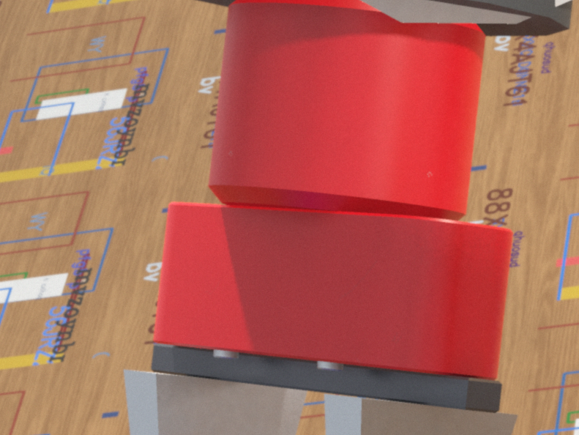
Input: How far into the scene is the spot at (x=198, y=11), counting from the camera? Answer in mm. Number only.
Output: 3379
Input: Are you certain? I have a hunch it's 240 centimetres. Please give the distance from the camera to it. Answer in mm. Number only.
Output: 3379
